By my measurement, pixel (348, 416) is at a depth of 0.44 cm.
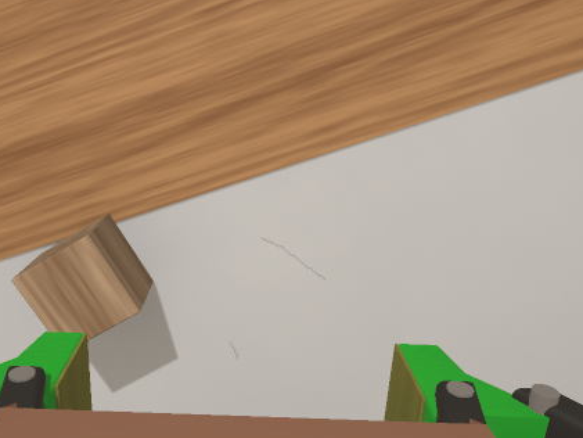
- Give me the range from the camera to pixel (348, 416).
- It looks closer to 23 cm, so I'd double-check that 0.44 cm.
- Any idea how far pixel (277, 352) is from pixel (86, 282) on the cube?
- About 8 cm.
